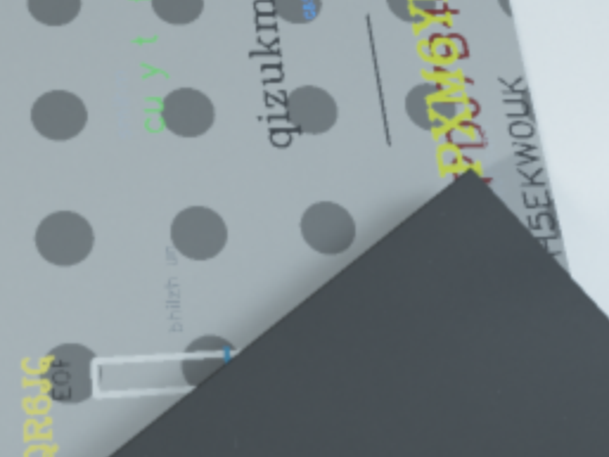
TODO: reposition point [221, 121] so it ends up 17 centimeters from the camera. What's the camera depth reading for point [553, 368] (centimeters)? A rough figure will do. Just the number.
26
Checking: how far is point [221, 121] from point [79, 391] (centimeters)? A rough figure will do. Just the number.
12
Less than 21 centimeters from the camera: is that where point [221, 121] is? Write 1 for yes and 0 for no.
0
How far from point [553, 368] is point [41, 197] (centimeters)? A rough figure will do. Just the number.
19
